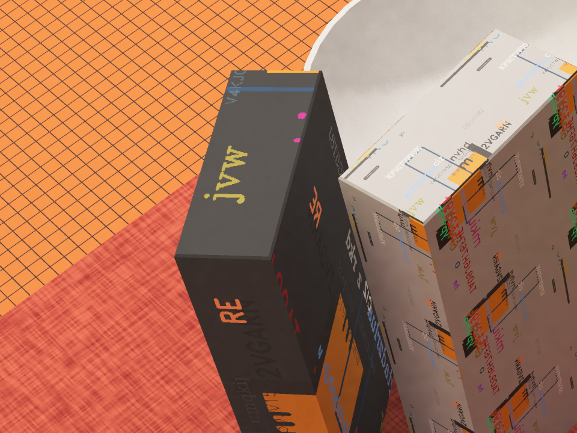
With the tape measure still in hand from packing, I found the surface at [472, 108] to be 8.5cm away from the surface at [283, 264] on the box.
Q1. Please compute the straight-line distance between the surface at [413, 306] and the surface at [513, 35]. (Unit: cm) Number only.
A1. 26.3

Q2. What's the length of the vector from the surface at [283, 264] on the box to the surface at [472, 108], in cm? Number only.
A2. 8.5

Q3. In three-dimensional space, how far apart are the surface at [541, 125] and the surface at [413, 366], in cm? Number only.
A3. 11.2

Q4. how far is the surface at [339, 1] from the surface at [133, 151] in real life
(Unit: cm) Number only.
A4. 25.7

